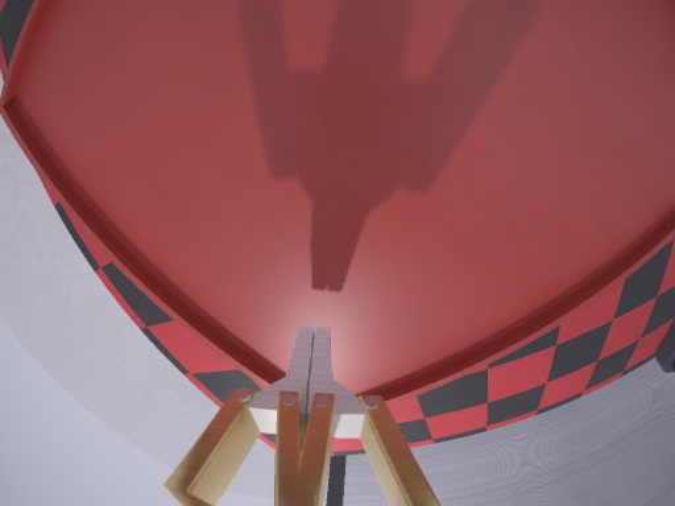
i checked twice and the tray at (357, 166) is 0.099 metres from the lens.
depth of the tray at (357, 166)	0.099 metres
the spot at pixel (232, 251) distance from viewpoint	0.121 metres
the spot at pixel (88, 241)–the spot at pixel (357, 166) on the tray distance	0.16 metres
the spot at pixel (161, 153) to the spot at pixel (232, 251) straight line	0.051 metres
